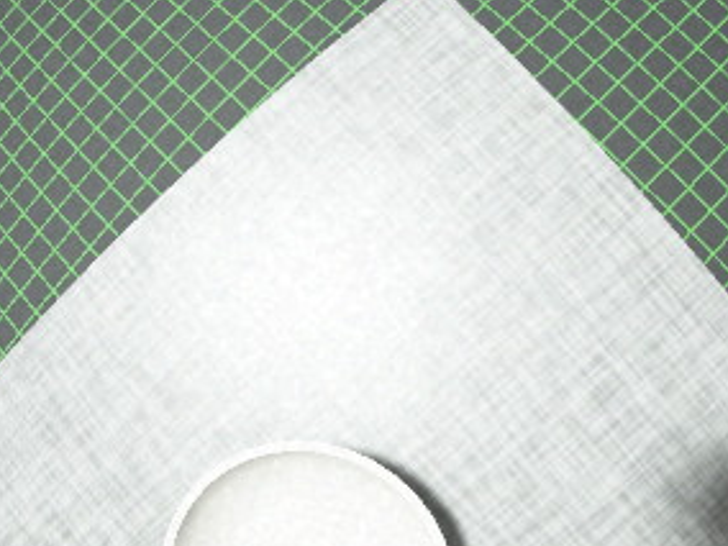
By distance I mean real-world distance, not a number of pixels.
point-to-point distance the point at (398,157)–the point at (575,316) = 8.1 centimetres
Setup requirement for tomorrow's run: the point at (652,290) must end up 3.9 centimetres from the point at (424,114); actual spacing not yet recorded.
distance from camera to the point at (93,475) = 27.2 centimetres
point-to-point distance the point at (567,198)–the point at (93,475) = 19.5 centimetres
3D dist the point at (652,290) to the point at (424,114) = 9.9 centimetres
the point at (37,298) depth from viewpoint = 28.5 centimetres
